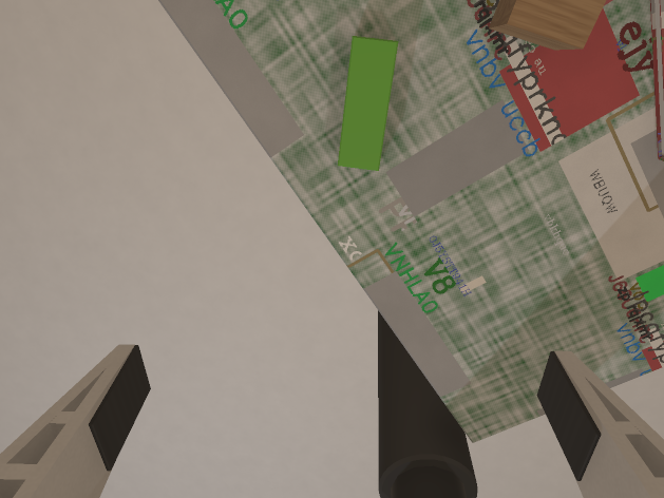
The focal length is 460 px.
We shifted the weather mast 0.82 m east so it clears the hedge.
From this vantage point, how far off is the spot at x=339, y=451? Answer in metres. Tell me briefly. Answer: Around 1.628 m.
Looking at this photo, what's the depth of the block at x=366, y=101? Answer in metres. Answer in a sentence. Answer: The block at x=366, y=101 sits about 0.288 m away.
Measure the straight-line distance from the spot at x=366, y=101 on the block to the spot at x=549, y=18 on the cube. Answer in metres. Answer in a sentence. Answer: My estimate is 0.108 m.
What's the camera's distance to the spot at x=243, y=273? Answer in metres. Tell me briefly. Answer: Estimated at 1.382 m.
